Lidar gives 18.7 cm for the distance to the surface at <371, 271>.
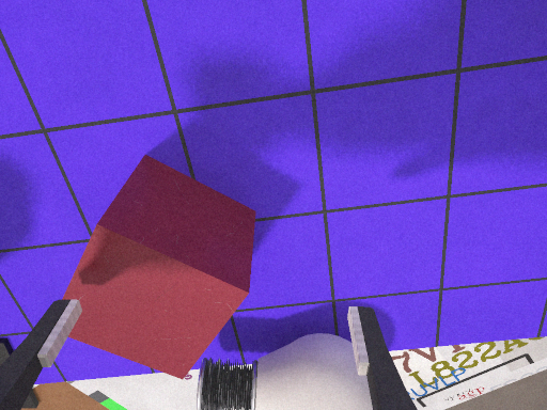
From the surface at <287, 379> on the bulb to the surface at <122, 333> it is 7.4 cm.
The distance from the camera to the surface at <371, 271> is 18.7 cm.
